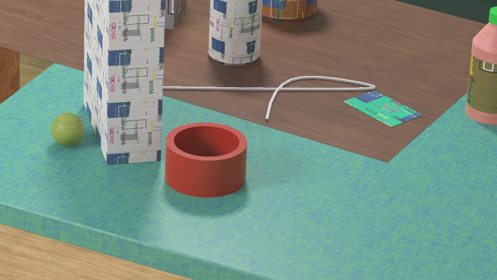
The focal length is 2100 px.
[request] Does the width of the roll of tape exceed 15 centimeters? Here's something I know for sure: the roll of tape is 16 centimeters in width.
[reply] yes
